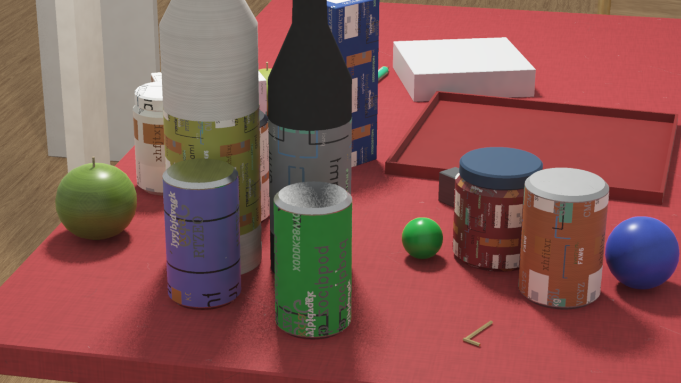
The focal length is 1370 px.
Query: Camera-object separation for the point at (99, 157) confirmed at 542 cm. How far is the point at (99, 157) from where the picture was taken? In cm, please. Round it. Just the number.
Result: 542
